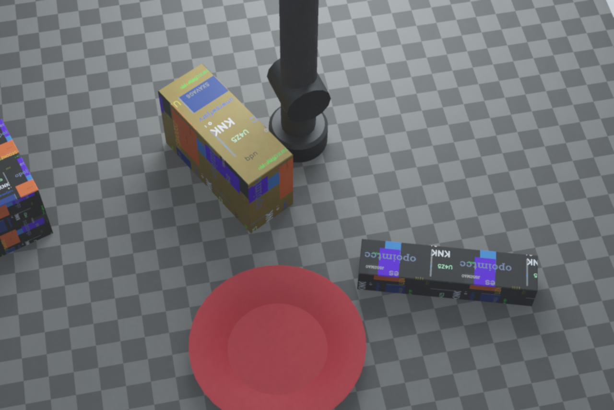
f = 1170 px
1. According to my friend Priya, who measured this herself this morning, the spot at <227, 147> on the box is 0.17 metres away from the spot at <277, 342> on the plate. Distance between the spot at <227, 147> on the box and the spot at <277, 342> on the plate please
I get 0.17 metres.
